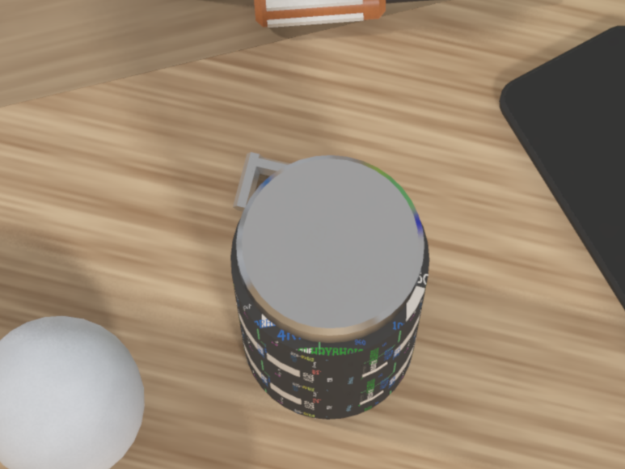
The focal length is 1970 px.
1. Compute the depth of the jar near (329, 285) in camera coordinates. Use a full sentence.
The distance from the camera to the jar near (329, 285) is 0.68 m.
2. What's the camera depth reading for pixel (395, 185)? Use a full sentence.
Seen from the camera, pixel (395, 185) lies at a depth of 0.69 m.
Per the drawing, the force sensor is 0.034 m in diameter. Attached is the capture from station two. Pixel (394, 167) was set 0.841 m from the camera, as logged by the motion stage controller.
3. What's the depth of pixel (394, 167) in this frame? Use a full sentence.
The distance between the lens and pixel (394, 167) is 0.841 m.
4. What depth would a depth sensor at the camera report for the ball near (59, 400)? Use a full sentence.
The distance between the lens and the ball near (59, 400) is 0.746 m.
